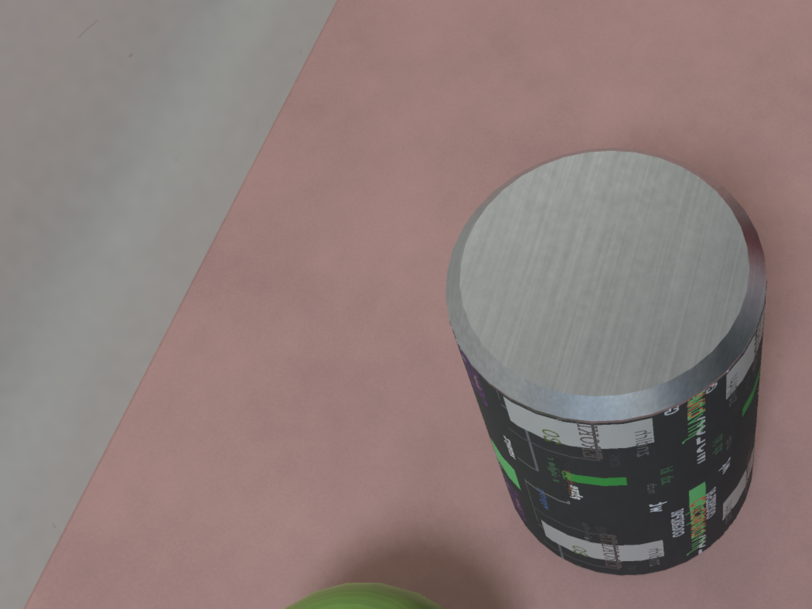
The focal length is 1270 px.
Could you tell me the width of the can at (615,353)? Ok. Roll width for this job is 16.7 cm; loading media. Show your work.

Distance from the camera ~ 29.2 cm
Opposite edges: (459, 349), (759, 372)
Size in the image = sqrt((759 - 459)**2 + (372 - 349)**2) = 301 px
True size = distance from the camera * size in the image / focal length = 29.2 * 301 / 1270 = 6.9 cm
